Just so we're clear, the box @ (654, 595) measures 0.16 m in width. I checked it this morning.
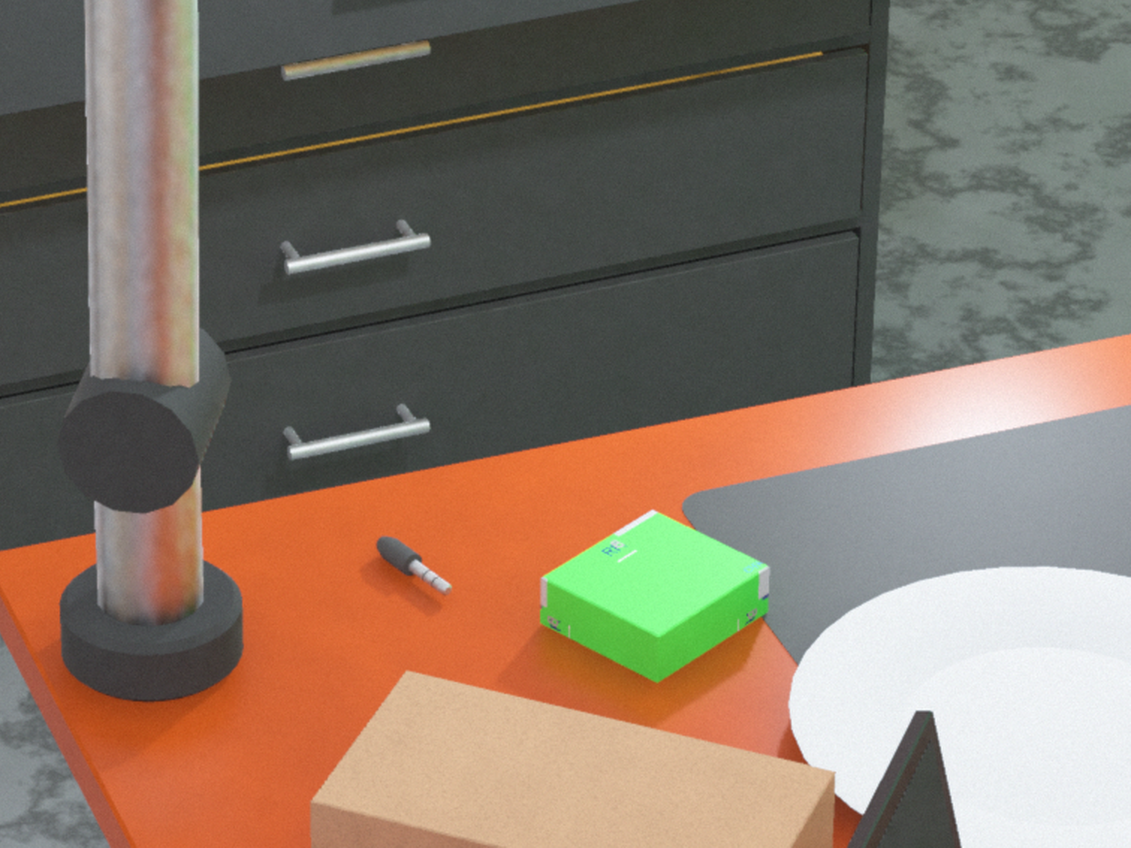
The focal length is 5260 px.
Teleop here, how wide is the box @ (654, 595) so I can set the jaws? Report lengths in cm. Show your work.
Physical size ≈ 16.0 cm (your figure)
No estimate is needed, so the answer is 16.0 cm.
